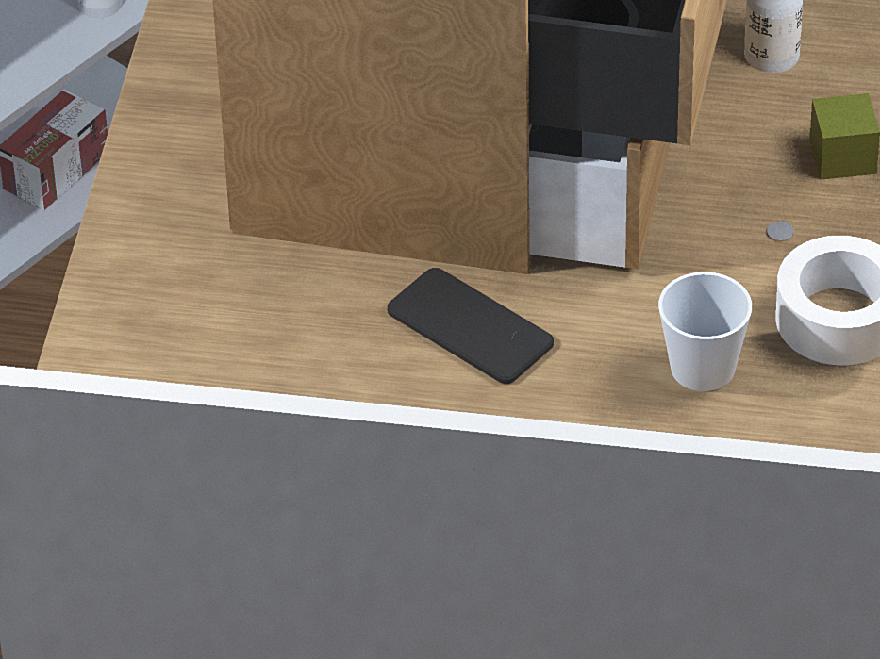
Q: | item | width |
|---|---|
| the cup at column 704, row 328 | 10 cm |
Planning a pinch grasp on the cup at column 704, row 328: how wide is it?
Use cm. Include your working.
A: Physical size ≈ 10.0 cm (as stated)
There's nothing to calculate: the width is 10.0 cm.
